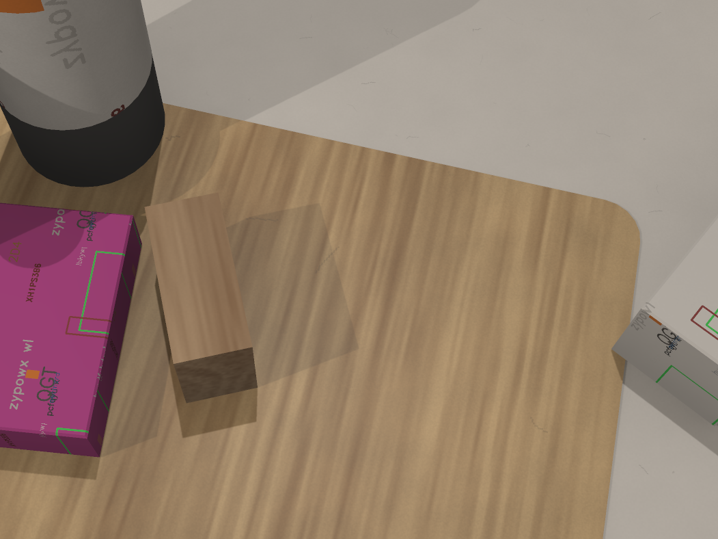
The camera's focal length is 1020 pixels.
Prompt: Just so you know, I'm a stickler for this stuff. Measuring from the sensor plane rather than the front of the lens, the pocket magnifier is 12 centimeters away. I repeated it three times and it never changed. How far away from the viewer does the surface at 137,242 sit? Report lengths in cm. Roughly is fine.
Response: The surface at 137,242 sits 38 centimeters from the camera.

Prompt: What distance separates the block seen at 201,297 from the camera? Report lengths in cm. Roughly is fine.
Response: The camera is separated from the block seen at 201,297 by 33 centimeters.

